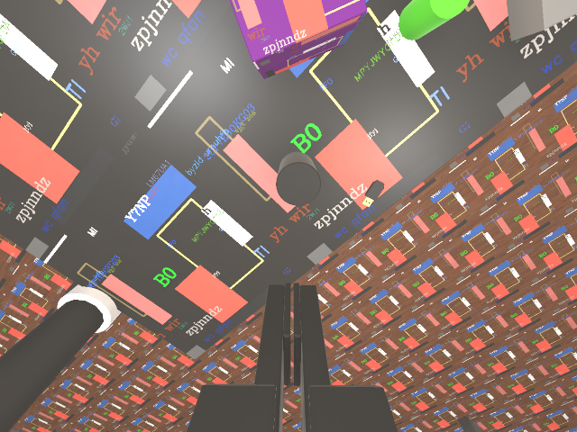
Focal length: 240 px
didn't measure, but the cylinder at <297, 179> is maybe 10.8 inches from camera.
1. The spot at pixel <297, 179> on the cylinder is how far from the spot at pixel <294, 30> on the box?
Approx. 5.1 inches.
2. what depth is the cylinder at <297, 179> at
Approx. 10.3 inches.
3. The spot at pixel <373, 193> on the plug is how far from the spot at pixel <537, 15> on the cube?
Approx. 9.3 inches.
